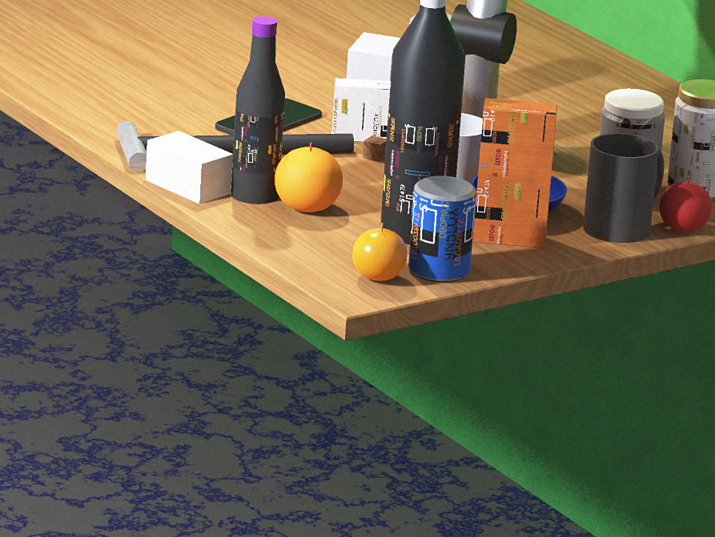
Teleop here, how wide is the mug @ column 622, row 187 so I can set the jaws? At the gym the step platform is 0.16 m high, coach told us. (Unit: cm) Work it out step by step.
Distance from the camera ≈ 483.1 cm
Endpoints: (586, 184), (658, 191)
Apparent span = sqrt((658 - 586)^2 + (191 - 184)^2) = 72 px
Focal length ≈ 3940 px
Physical span = distance from the camera * apparent span / focal length = 483.1 * 72 / 3940 = 8.8 cm
